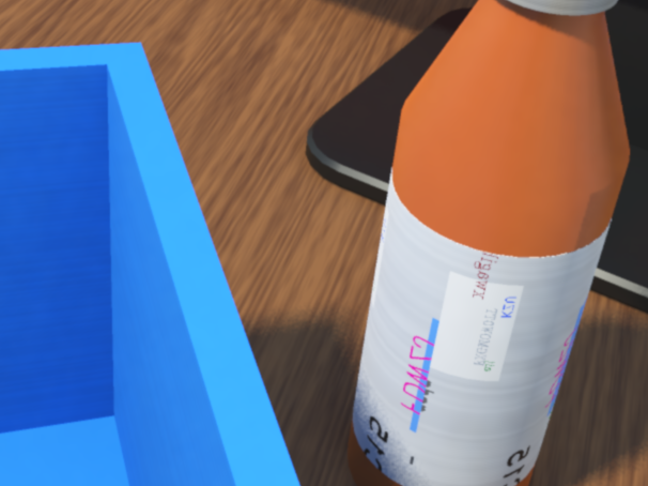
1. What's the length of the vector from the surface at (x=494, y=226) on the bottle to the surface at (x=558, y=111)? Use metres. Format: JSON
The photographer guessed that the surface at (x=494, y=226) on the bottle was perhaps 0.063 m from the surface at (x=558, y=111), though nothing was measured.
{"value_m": 0.029}
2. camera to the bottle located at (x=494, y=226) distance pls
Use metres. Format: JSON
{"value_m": 0.252}
